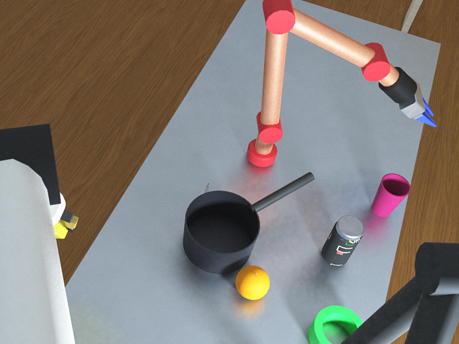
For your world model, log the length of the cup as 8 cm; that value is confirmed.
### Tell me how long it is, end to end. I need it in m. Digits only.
0.08

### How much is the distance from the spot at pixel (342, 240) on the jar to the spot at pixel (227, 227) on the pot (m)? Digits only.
0.2

